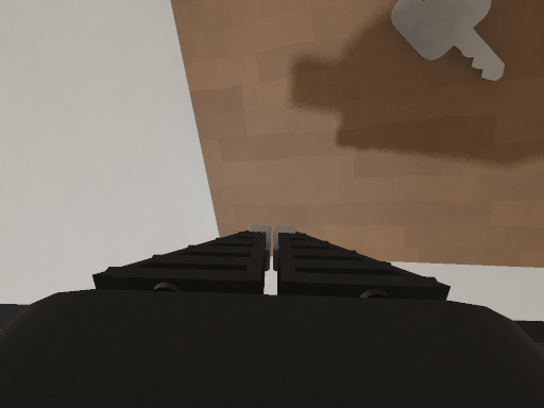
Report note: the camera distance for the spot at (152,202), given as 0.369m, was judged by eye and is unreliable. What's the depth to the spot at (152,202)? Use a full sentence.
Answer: The camera sees the spot at (152,202) at a depth of 0.193m.
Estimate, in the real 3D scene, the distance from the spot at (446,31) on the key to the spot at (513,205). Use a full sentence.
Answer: The straight-line distance between the spot at (446,31) on the key and the spot at (513,205) is 0.081m.
